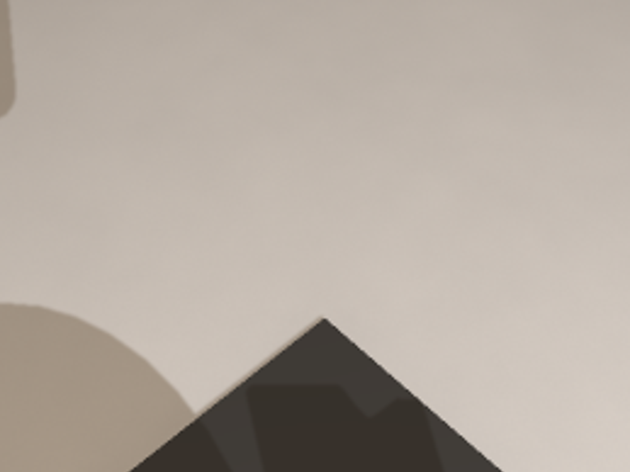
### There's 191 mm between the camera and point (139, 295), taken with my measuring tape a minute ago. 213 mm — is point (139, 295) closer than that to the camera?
yes

